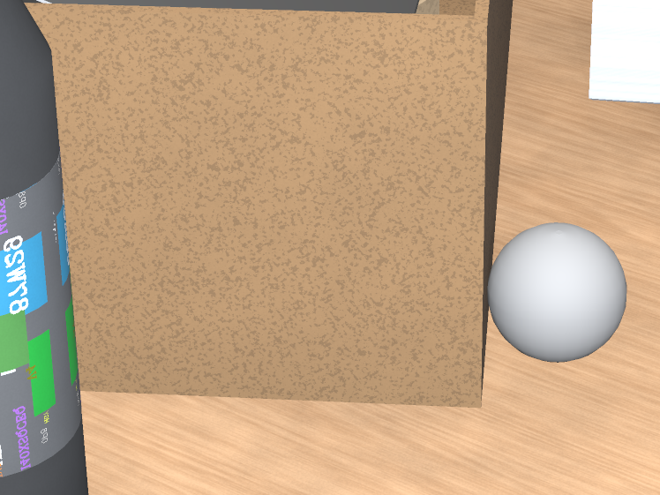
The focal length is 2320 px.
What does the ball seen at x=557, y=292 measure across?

About 55 mm

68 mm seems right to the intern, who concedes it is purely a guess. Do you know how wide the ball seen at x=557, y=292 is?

About 55 mm

